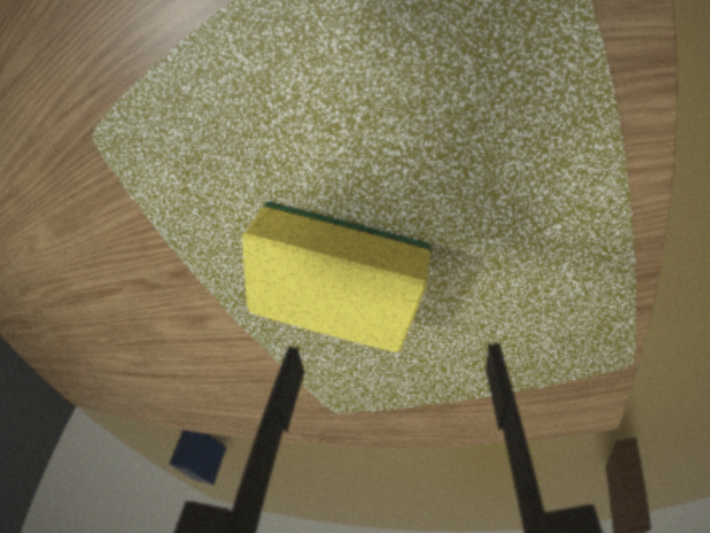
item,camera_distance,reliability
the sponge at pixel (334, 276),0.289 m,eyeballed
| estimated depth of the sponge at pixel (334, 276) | 0.23 m |
